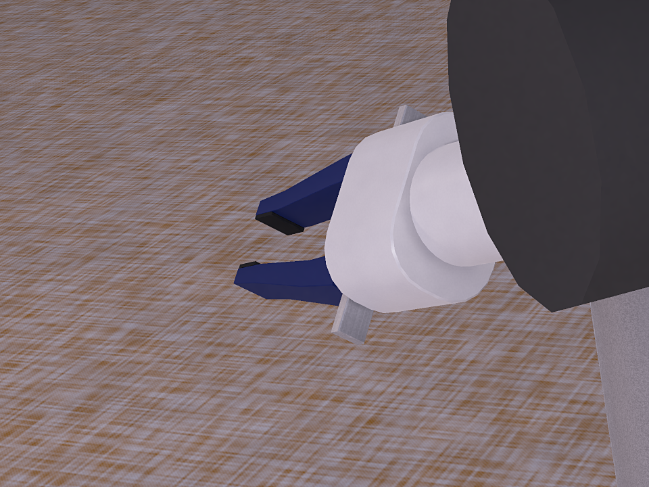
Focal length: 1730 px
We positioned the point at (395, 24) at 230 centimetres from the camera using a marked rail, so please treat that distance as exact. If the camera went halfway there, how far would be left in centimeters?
115 centimeters

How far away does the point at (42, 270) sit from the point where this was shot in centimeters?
158.8 centimeters

